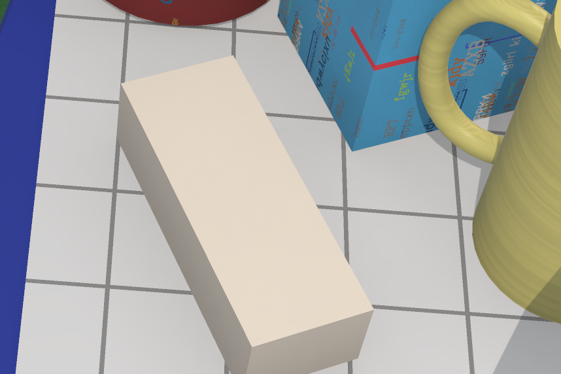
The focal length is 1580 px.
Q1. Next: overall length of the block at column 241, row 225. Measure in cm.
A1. 11.5

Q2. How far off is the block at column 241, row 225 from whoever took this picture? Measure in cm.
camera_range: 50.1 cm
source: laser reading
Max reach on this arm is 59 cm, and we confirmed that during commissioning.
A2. 50.1

